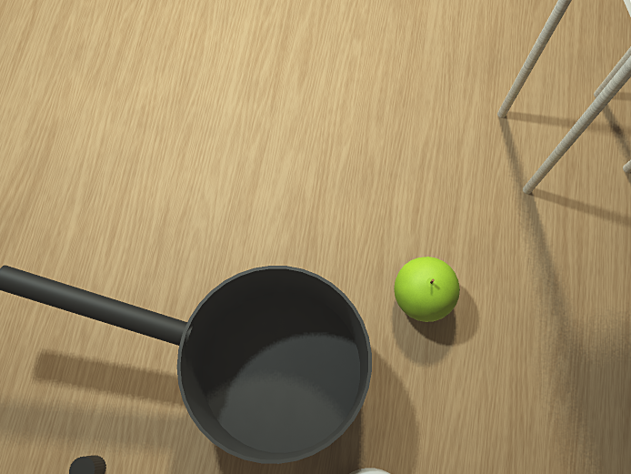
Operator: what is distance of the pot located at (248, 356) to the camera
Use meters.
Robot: The z-distance from the camera to the pot located at (248, 356) is 0.647 m.
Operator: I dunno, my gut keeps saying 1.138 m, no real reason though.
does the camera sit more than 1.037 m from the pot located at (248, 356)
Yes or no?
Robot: no
